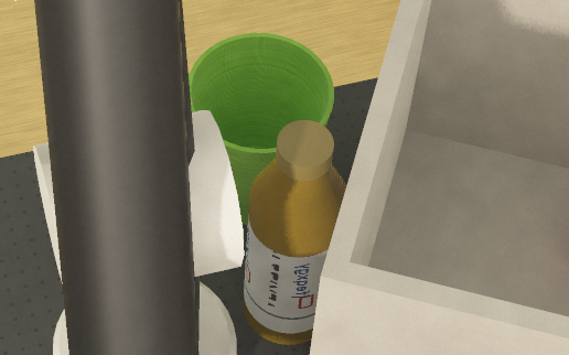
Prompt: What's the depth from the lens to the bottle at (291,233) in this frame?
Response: 34.6 inches.

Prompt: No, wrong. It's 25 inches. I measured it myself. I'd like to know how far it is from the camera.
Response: 25 inches.

